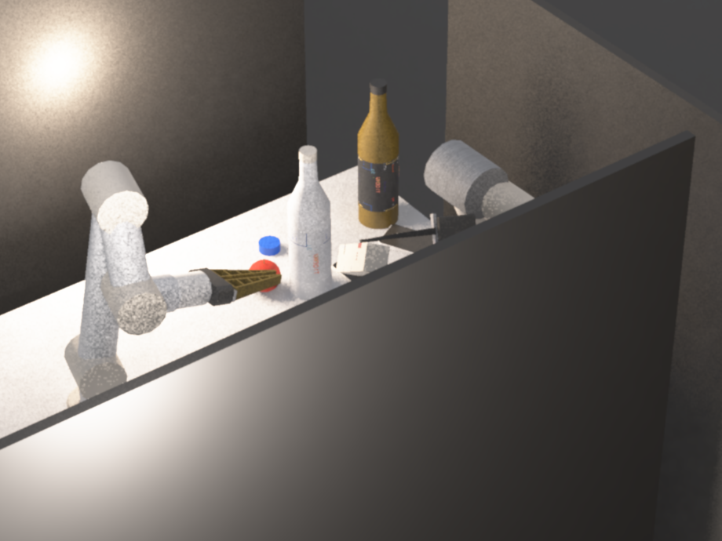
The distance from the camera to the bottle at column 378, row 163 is 13.5 feet.
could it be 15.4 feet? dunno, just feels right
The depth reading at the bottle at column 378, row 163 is 13.5 feet.
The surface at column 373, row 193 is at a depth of 13.6 feet.
